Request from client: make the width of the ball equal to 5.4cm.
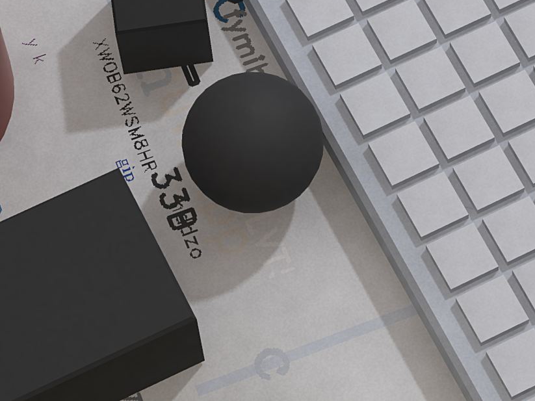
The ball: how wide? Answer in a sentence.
The width of the ball is 4.2cm.
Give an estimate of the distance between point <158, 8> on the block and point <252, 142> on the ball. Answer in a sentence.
A string stretched from point <158, 8> on the block to point <252, 142> on the ball would measure 6.1cm.
